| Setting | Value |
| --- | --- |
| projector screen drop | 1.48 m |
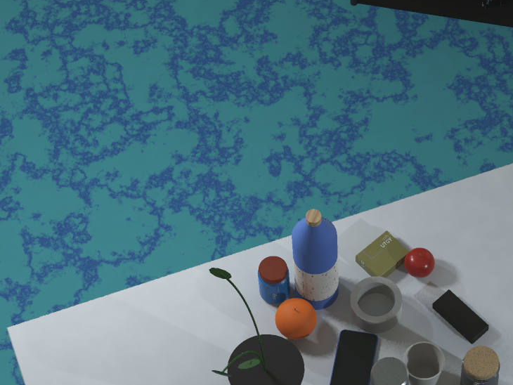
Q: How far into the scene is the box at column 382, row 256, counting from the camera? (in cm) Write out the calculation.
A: Actual span ≈ 9.3 cm
Edges: (365, 271), (399, 243)
Apparent span = √((399 - 365)² + (271 - 243)²) = 44 px
Focal length ≈ 2130 px
Depth = focal length · actual span / apparent span = 2130 · 9.3 / 44 = 450.2 cm
